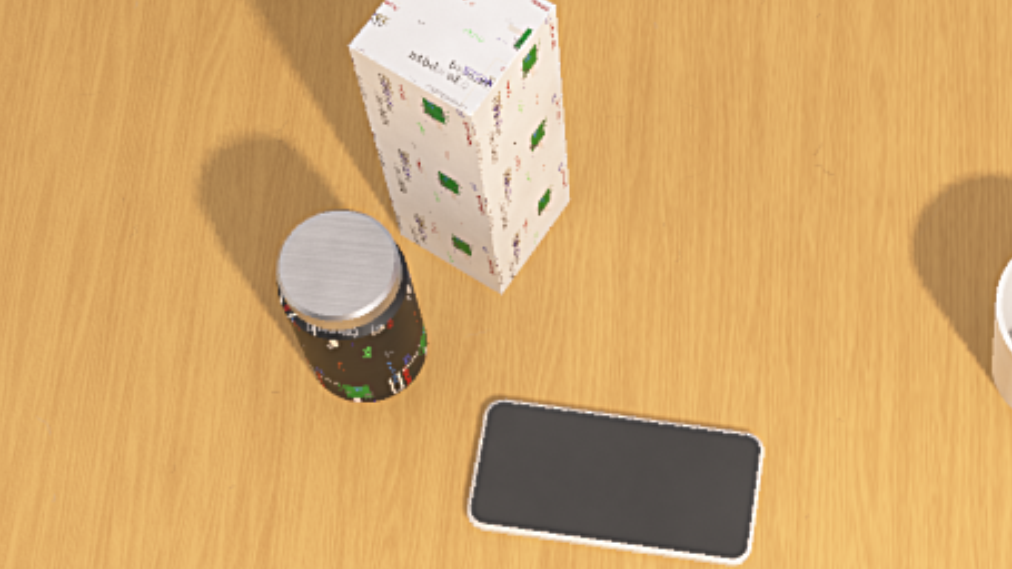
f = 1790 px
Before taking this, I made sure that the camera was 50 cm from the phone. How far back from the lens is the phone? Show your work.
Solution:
Depth ≈ 50.0 cm, as given
There's nothing to calculate: the depth is 50.0 cm.
